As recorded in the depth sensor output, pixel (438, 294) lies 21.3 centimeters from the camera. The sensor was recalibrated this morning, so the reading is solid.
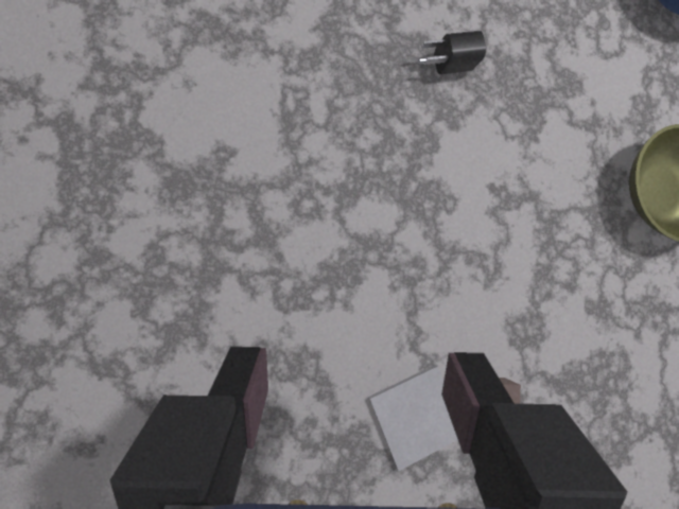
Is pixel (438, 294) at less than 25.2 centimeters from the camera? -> Yes.
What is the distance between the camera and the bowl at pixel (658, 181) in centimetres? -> About 23.9 centimeters.
